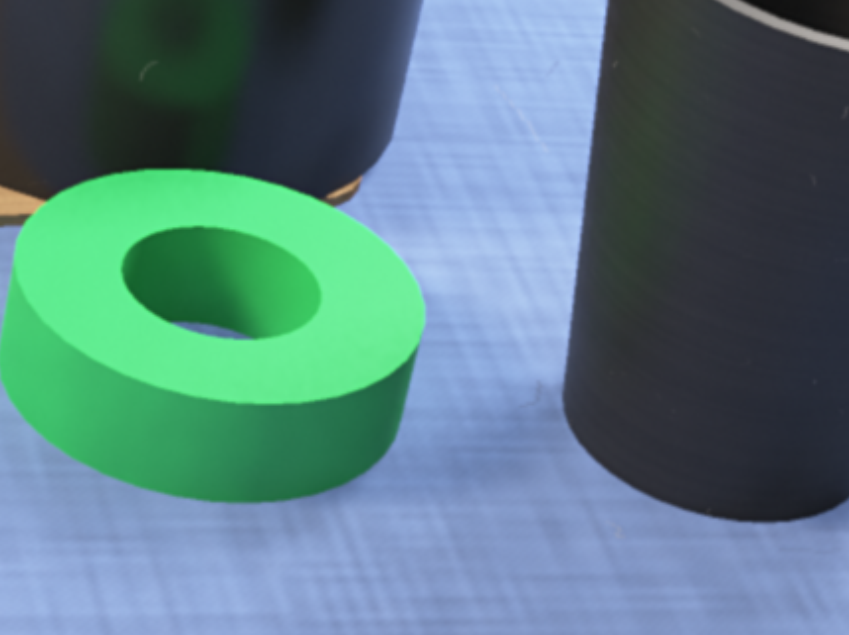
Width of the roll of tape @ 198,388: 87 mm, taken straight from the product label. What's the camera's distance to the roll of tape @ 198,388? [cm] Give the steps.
True span = 8.7 cm (your figure)
Endpoints: (6, 302), (412, 371)
Span in pixels = √((412 − 6)² + (371 − 302)²) = 412 px
Focal length ≈ 3890 px
Depth = focal length × true span ÷ span in pixels = 3890 × 8.7 ÷ 412 = 82.1 cm
